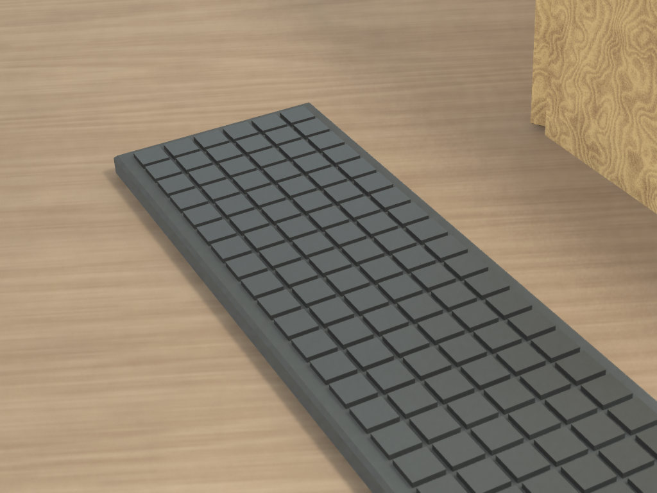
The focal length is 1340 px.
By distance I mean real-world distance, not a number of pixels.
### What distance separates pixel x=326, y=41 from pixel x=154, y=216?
9.9 inches.

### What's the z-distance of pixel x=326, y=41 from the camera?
37 inches.

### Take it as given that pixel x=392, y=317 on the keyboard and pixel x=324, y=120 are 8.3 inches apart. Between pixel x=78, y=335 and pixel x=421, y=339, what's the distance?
6.8 inches.

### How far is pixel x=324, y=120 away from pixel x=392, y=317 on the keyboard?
8.3 inches.

